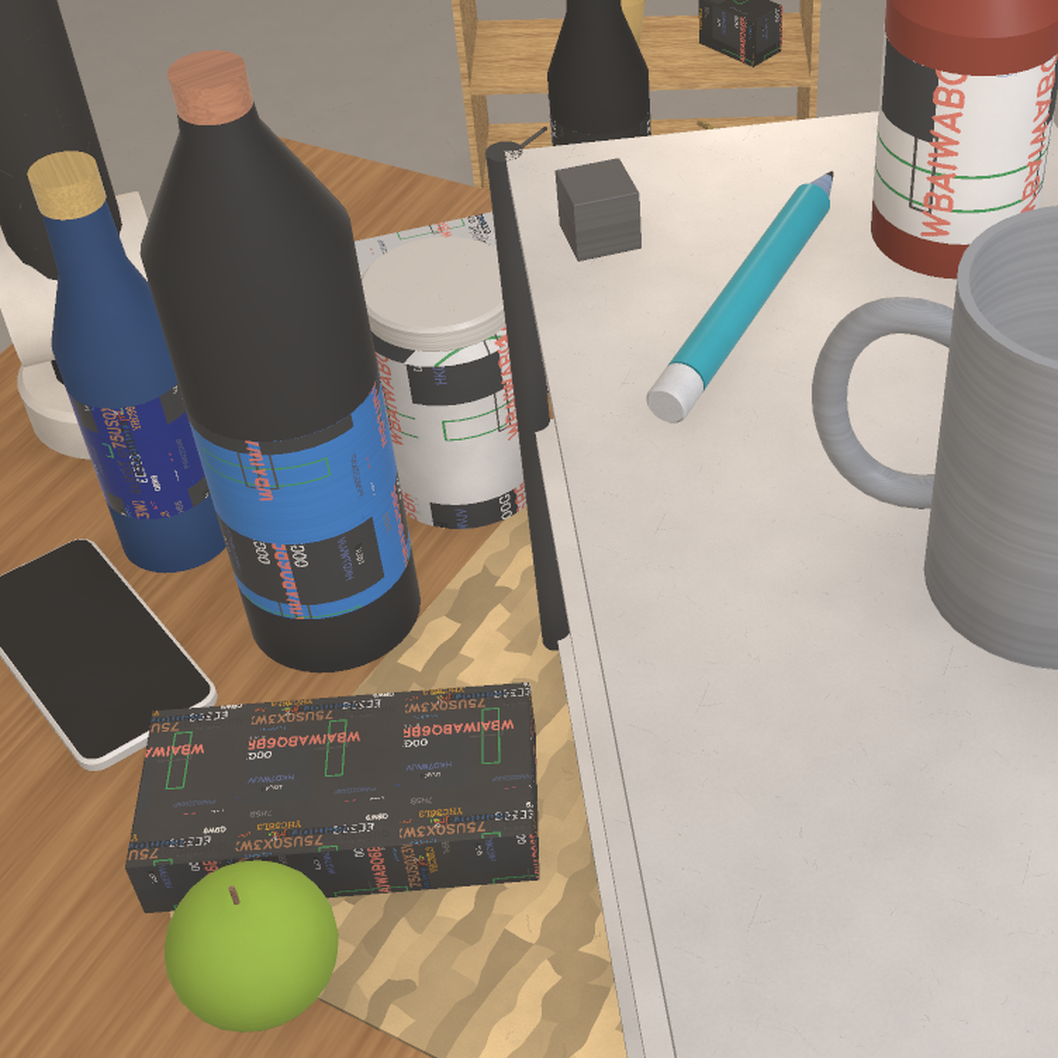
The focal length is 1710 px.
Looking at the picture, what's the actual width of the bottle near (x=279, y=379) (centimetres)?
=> 8.5 cm
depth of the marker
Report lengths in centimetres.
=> 57.8 cm
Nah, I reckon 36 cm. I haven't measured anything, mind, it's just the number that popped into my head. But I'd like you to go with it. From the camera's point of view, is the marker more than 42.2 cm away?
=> yep
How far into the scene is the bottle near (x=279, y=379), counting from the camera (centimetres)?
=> 72.7 cm
